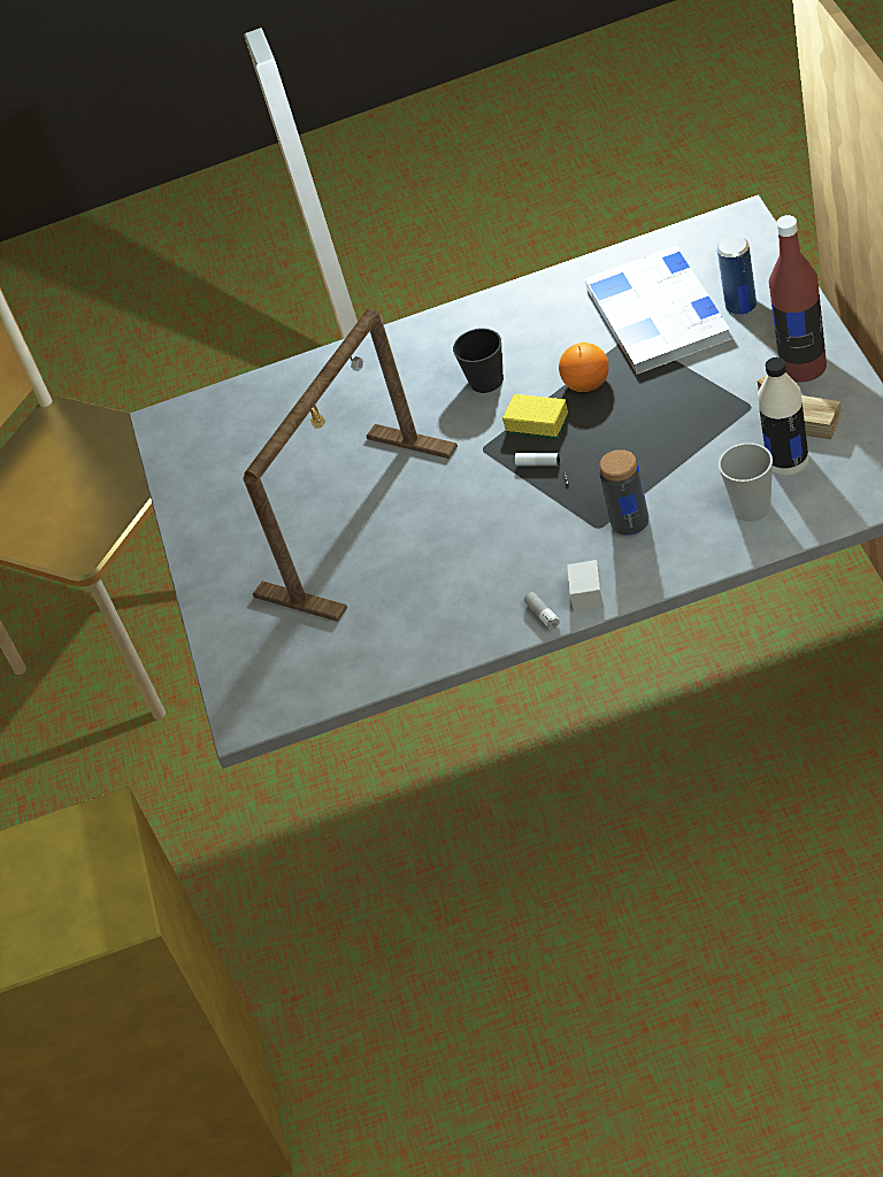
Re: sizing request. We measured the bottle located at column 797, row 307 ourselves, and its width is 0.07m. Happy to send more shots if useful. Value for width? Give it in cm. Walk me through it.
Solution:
Physical span = 7.0 cm, as given
Answer: 7.0 cm
